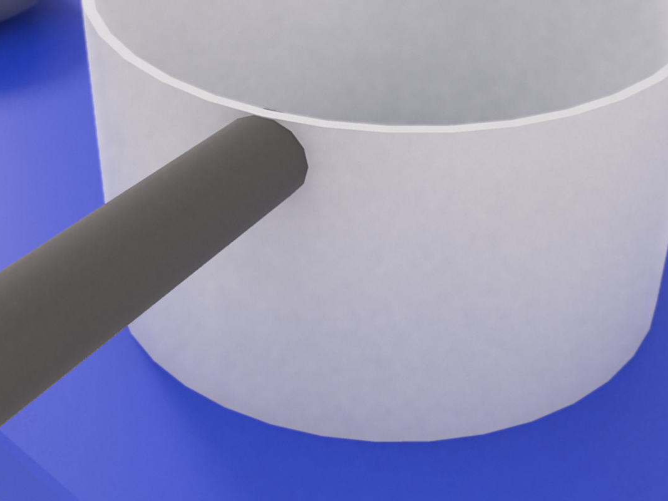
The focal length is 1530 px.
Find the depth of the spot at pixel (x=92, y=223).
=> 290 millimeters
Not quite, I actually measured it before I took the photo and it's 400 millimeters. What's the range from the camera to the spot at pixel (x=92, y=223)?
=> 400 millimeters
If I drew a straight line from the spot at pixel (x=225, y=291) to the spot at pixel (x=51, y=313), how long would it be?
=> 175 millimeters
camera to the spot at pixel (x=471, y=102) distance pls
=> 719 millimeters
